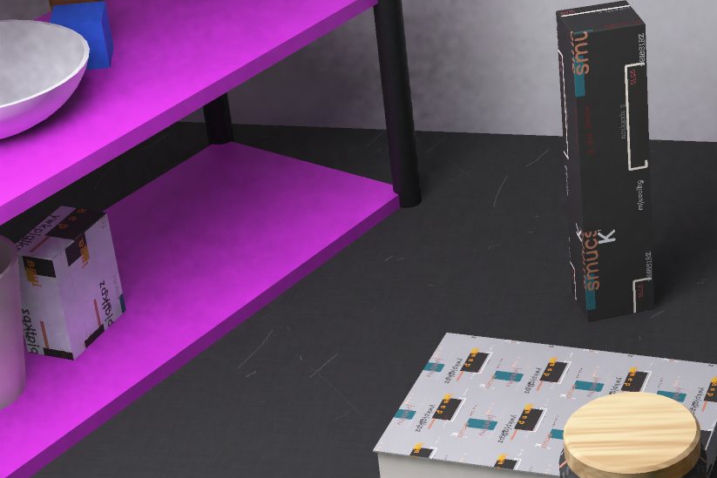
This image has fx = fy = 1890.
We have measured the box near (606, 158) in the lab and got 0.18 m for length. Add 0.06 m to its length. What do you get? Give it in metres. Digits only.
0.24
